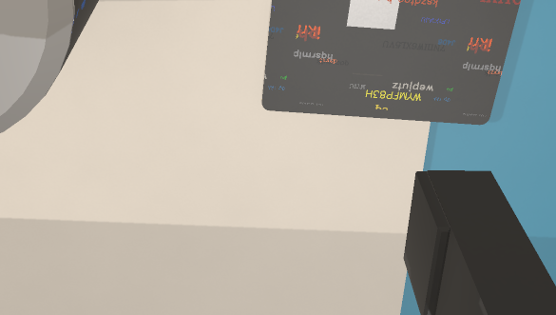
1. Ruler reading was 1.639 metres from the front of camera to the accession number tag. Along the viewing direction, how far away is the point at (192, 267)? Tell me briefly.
Somewhere near 0.31 metres.
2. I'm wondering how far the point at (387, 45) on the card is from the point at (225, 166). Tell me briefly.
Looks like 0.077 metres.
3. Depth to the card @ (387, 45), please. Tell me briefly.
Approximately 0.264 metres.
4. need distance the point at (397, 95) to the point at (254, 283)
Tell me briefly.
They're about 0.103 metres apart.
